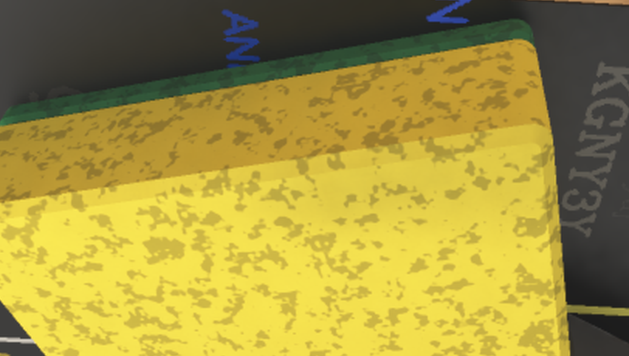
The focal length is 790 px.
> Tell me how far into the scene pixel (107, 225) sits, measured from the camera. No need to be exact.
Approximately 0.14 m
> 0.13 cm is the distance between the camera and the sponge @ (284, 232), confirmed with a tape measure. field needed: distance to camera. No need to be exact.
About 0.13 m, going by the photo. Is 0.13 cm a typo?
